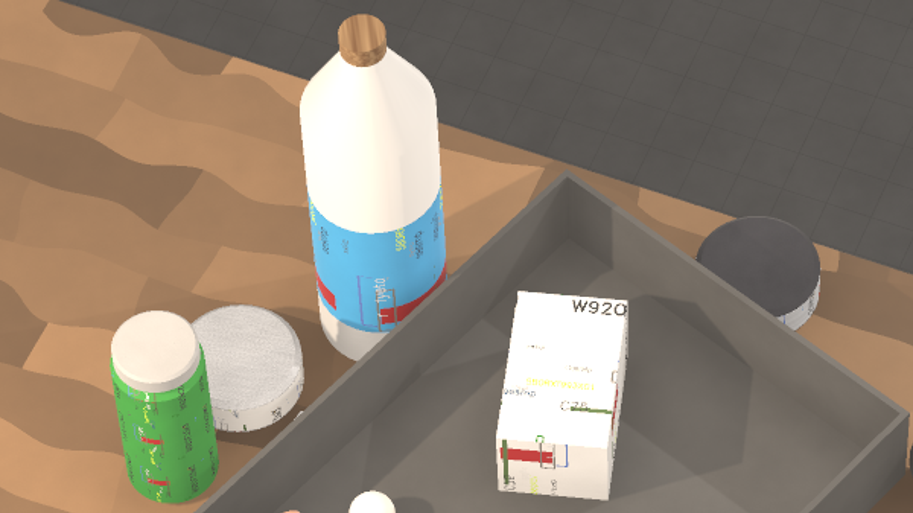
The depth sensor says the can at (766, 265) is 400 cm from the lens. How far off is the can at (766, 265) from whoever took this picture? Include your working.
Depth = 400.0 cm (given)
Answer: 400.0 cm
